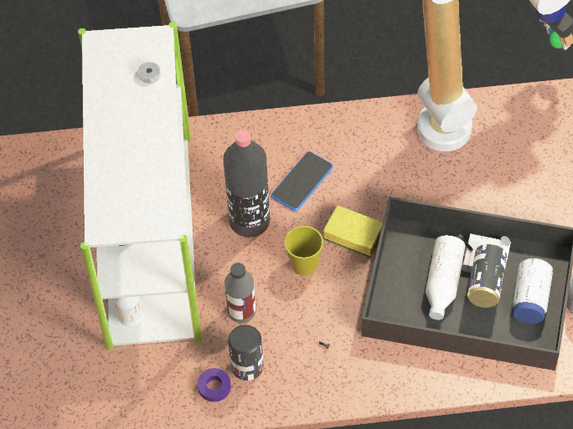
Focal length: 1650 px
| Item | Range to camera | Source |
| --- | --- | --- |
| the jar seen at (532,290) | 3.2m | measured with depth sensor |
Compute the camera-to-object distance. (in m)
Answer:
3.2m
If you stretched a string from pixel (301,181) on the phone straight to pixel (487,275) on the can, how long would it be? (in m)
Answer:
0.5m
